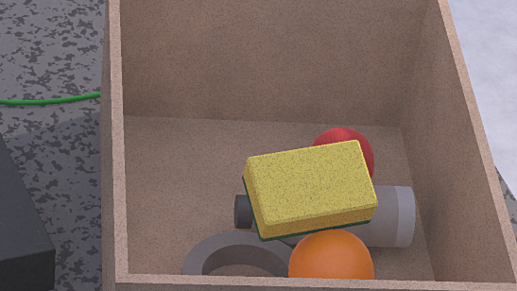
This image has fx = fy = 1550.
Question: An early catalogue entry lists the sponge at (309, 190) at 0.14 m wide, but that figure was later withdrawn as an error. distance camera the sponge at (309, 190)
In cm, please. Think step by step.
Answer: Real size: about 6.9 cm
Edge pixels: (302, 148), (317, 232)
Size in the image = sqrt((317 - 302)^2 + (232 - 148)^2) = 85 px
Distance = focal length * real size / size in the image = 1550 * 6.9 / 85 = 125.8 cm
